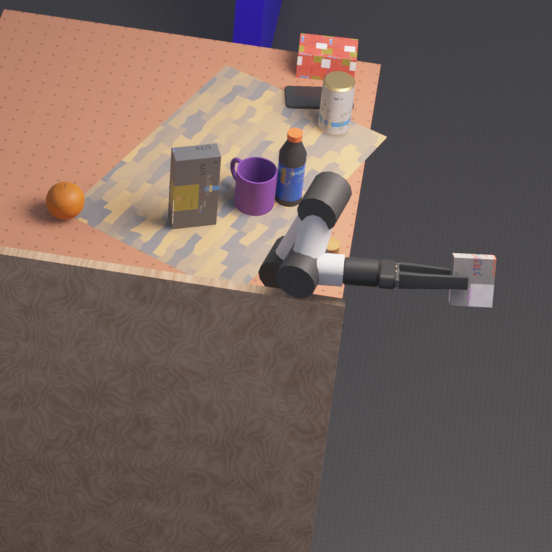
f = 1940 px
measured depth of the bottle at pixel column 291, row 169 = 376 centimetres
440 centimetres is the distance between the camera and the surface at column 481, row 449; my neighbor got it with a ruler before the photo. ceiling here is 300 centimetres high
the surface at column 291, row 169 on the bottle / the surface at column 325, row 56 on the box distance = 42 centimetres
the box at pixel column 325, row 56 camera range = 406 centimetres
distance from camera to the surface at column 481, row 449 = 440 centimetres
